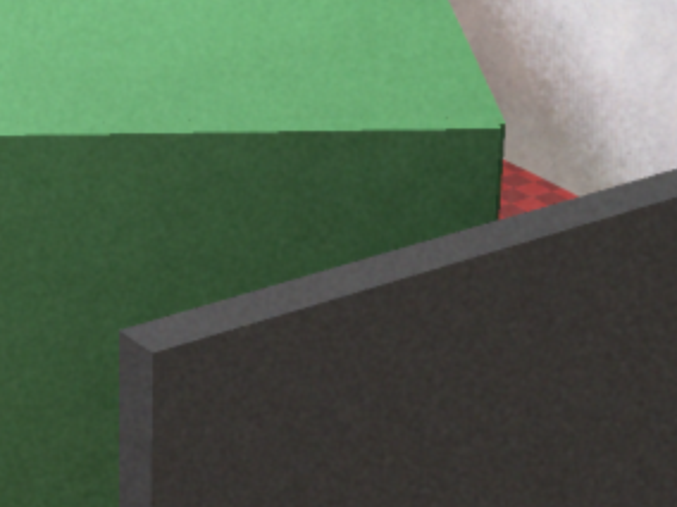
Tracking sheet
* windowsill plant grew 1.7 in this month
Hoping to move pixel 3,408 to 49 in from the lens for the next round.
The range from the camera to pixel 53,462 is 49.1 in.
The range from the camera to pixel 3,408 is 48.5 in.
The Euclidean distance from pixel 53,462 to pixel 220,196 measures 6.1 in.
